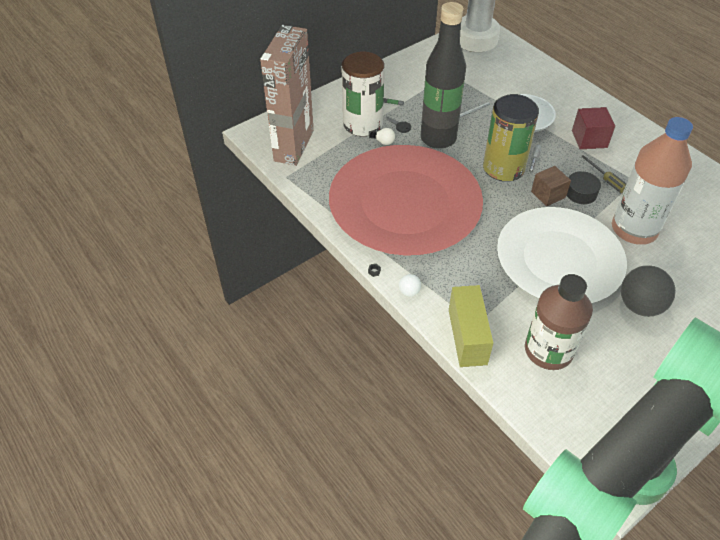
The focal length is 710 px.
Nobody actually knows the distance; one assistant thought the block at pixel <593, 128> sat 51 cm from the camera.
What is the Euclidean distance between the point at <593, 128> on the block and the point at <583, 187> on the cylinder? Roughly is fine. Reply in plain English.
A straight line from the point at <593, 128> on the block to the point at <583, 187> on the cylinder would be 12 cm long.

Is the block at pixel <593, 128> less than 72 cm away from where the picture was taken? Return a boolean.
False

